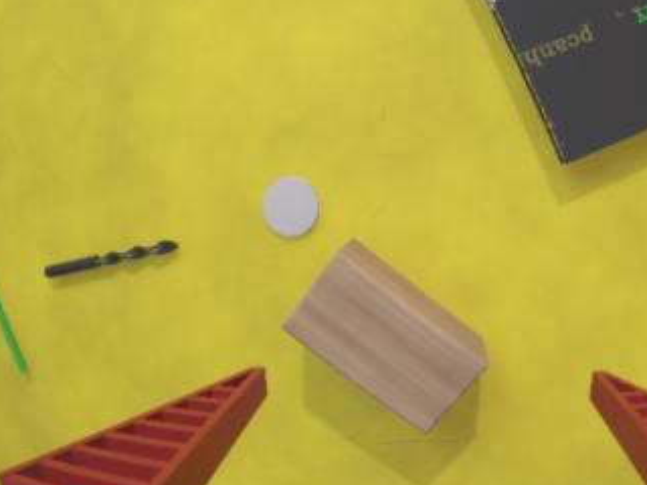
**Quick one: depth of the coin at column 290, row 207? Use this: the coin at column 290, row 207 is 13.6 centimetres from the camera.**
13.6 centimetres

